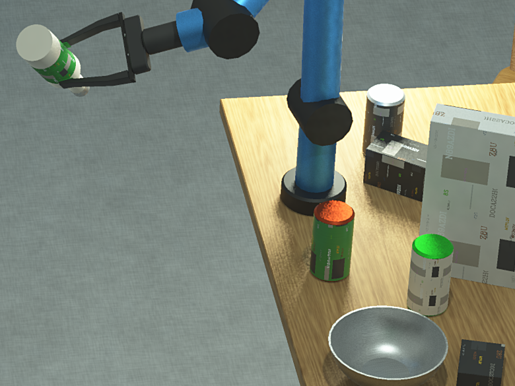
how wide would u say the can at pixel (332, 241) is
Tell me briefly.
I'd estimate 0.06 metres.
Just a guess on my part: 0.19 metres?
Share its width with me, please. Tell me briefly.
Somewhere near 0.06 metres.
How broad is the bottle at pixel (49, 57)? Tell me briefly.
Around 0.06 metres, I'd say.
